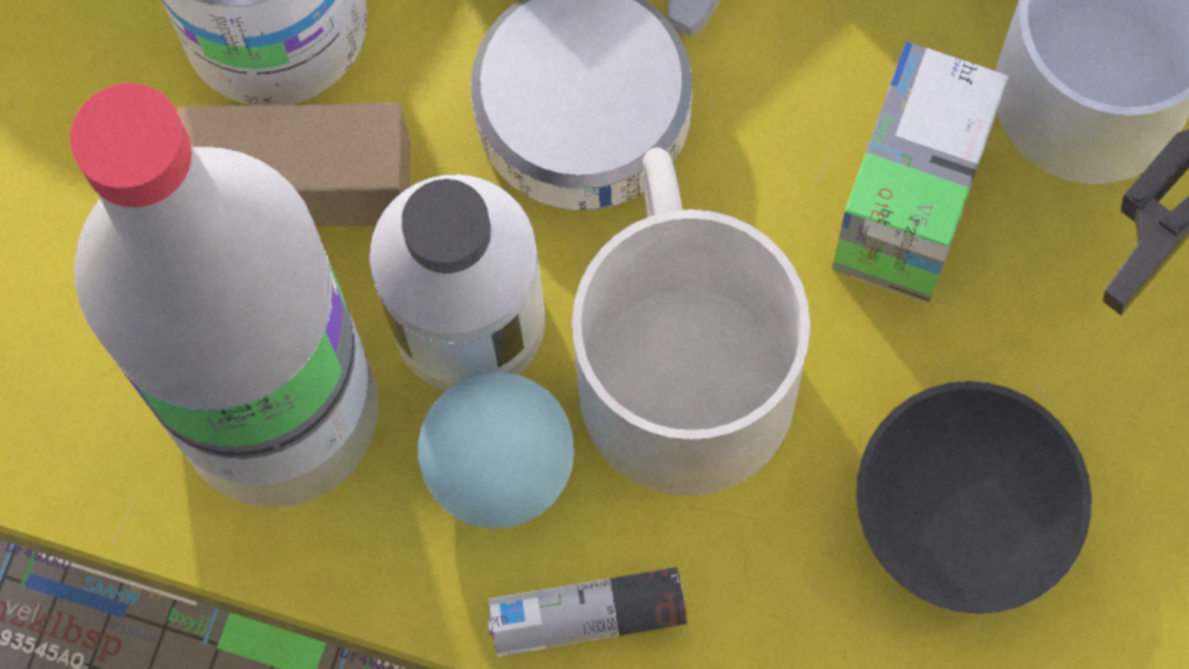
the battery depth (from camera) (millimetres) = 925
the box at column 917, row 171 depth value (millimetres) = 928
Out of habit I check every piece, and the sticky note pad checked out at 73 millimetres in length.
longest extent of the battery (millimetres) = 71
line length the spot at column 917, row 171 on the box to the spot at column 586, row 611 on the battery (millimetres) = 198
